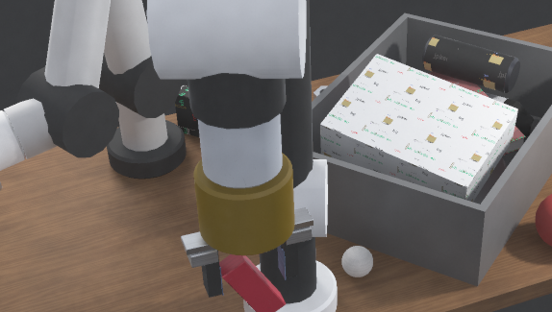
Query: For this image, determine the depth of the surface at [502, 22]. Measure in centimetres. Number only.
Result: 346.5
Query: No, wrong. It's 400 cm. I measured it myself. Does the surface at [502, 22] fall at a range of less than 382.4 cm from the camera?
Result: nope
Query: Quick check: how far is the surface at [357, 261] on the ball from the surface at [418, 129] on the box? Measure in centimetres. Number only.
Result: 22.3
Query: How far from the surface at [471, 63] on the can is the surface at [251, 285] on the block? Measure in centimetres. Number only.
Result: 87.6
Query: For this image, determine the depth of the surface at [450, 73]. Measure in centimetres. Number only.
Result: 170.2
